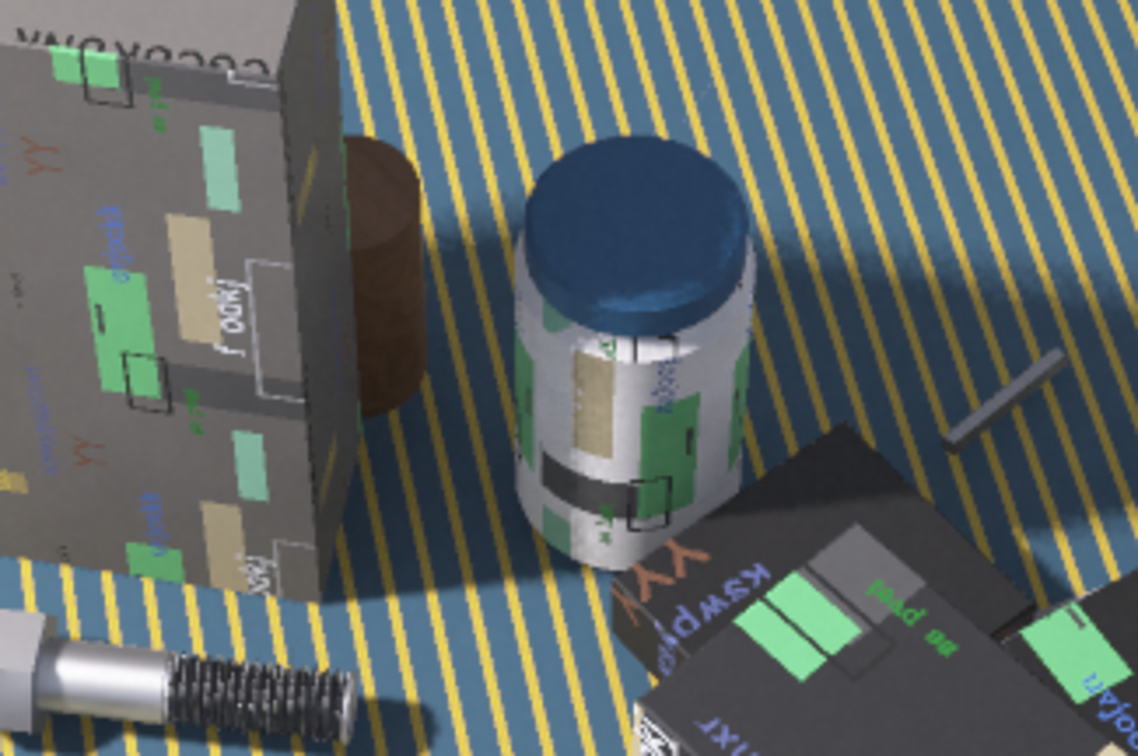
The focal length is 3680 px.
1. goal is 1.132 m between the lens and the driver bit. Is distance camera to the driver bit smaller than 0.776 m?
No
